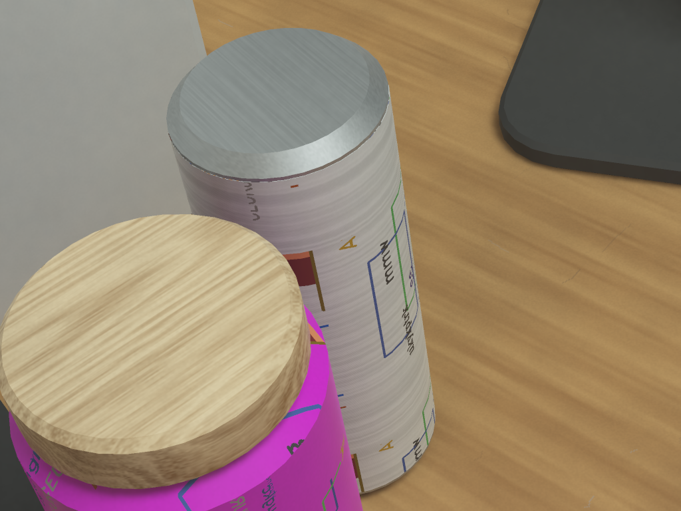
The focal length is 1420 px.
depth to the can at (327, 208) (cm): 33
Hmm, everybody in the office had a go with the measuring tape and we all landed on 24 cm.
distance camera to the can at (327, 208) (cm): 24
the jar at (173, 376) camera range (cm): 19
